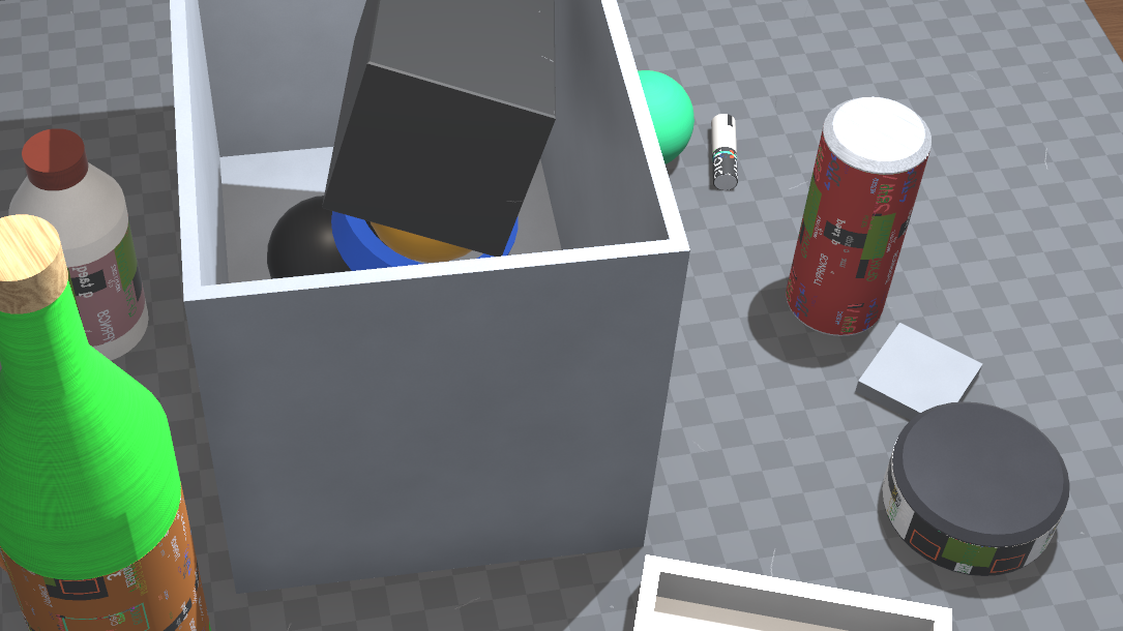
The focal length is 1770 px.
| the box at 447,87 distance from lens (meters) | 0.738 |
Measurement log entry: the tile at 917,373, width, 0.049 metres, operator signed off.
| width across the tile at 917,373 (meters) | 0.049 |
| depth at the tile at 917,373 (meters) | 0.936 |
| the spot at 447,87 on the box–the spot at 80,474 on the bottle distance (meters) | 0.225 |
